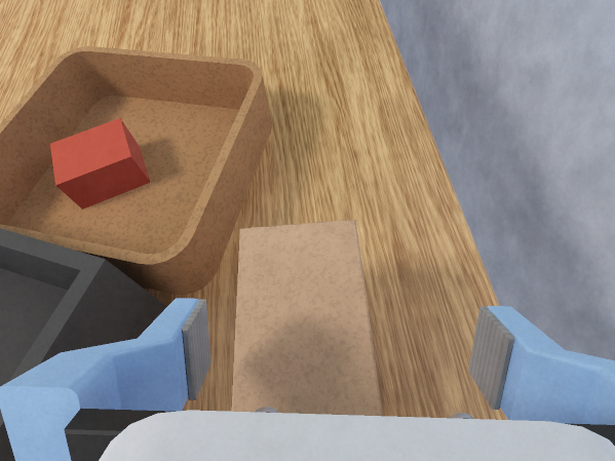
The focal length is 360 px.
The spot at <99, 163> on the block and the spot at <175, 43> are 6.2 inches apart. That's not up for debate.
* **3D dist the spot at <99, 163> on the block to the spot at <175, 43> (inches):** 6.2
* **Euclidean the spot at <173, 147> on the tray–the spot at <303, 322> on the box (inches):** 7
